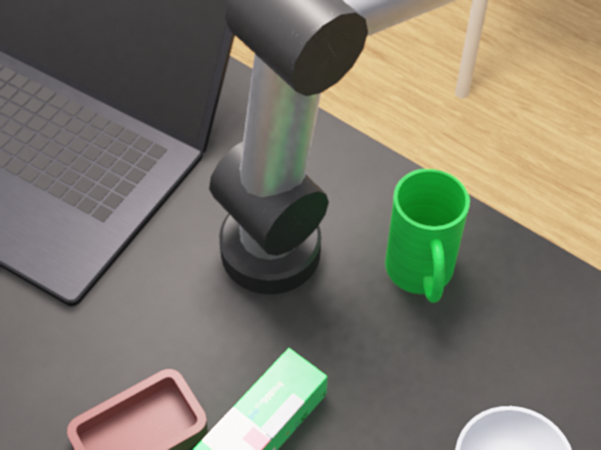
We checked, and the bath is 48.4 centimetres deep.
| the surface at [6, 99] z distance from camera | 114 centimetres |
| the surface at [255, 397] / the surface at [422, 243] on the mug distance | 20.5 centimetres |
